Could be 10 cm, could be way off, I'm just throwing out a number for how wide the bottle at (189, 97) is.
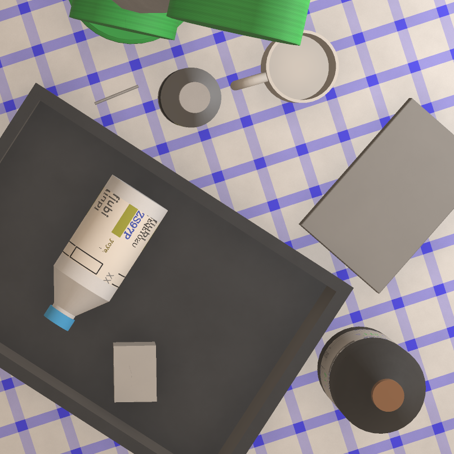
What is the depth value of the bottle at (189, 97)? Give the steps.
True size ≈ 6.3 cm
Edge pixels: (157, 97), (221, 97)
Apparent size = 221 - 157 = 64 px
Focal length ≈ 3210 px
Distance from the camera = focal length × true size / apparent size = 3210 × 6.3 / 64 = 316.0 cm
